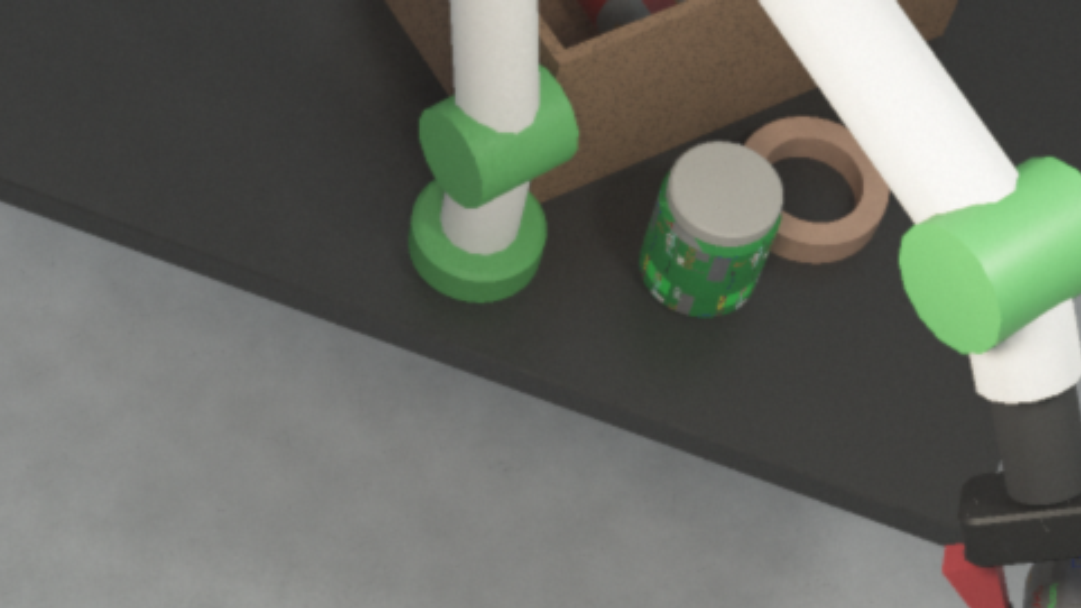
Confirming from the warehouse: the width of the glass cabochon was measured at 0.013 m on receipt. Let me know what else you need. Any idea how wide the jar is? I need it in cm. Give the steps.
Distance ≈ 171.7 cm
Opposite edges: (653, 210), (768, 248)
Apparent size = √((768 - 653)² + (248 - 210)²) = 121 px
Focal length ≈ 2490 px
Physical size = distance · apparent size / focal length = 171.7 · 121 / 2490 = 8.3 cm
